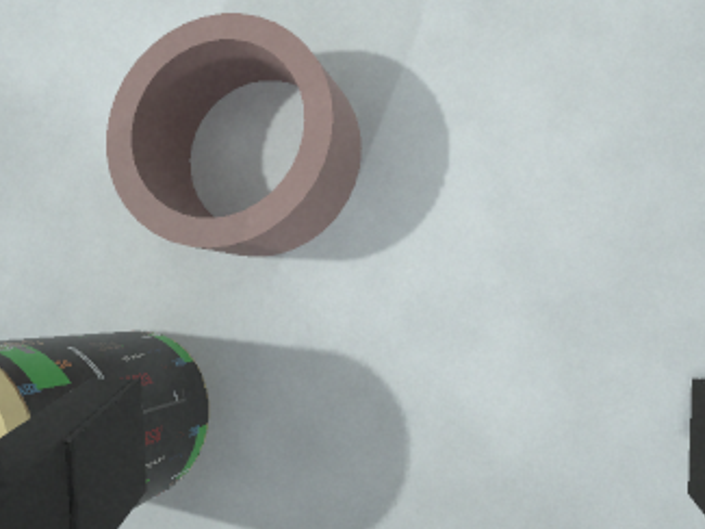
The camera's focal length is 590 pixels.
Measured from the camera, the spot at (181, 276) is 29.5 centimetres away.
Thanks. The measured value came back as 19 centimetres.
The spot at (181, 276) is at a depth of 19 centimetres.
